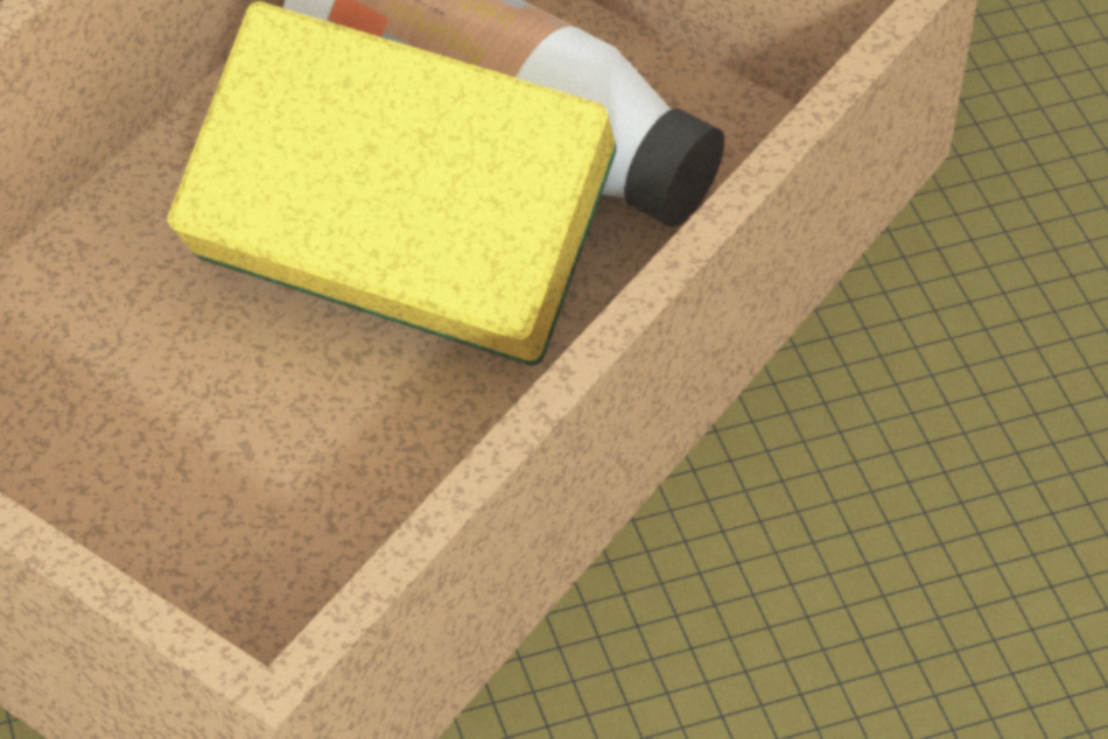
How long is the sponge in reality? around 10.5 centimetres
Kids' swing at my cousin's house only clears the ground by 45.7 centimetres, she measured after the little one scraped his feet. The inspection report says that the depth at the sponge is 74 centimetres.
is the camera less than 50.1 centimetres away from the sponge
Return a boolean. false
